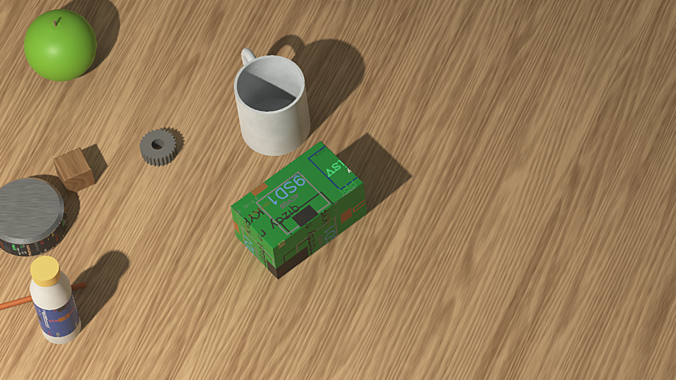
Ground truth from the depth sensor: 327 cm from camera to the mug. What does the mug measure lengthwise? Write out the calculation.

Distance = 327.0 cm (from the question)
Opposite edges: (265, 55), (279, 154)
Span in the image = √((279 - 265)² + (154 - 55)²) = 100 px
Focal length ≈ 2990 px
Actual span = distance · span in the image / focal length = 327.0 · 100 / 2990 = 10.9 cm
